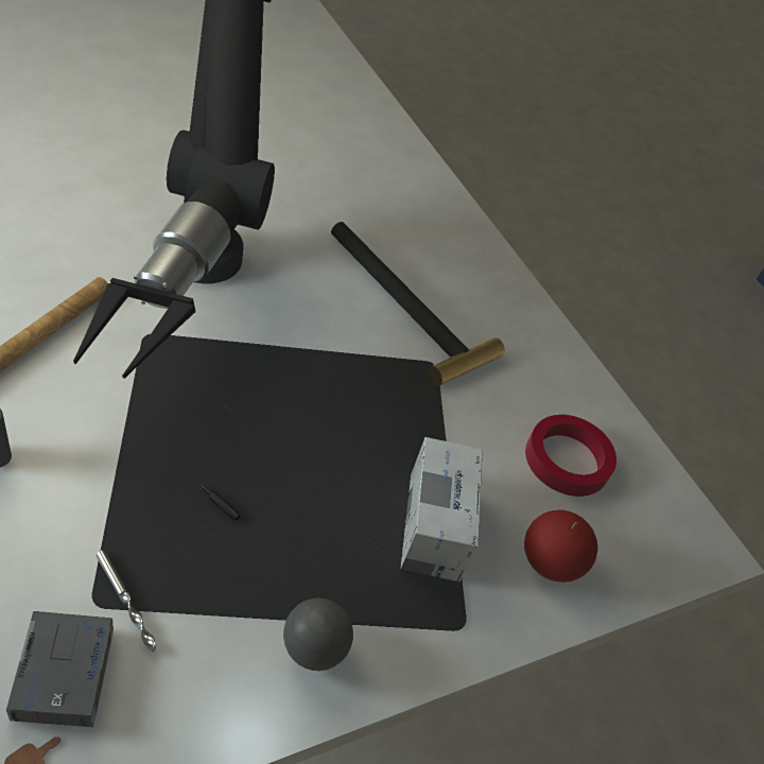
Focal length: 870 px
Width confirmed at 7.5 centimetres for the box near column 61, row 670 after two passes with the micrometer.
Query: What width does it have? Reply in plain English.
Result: The width of the box near column 61, row 670 is 7.5 centimetres.
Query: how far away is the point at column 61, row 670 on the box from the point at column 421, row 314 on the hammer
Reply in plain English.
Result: Straight-line distance, the point at column 421, row 314 on the hammer to the point at column 61, row 670 on the box: 61.9 centimetres.
